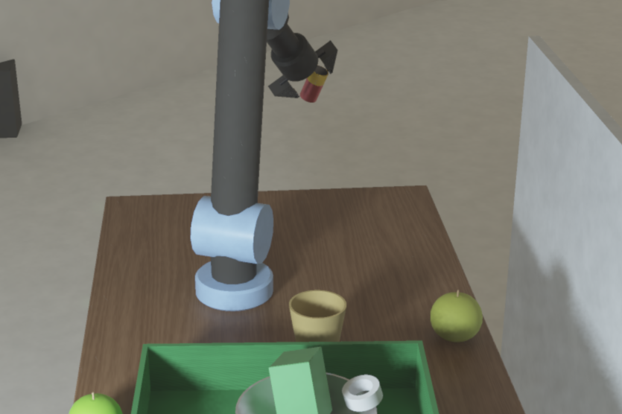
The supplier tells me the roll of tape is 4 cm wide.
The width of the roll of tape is 4 cm.
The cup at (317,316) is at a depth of 144 cm.
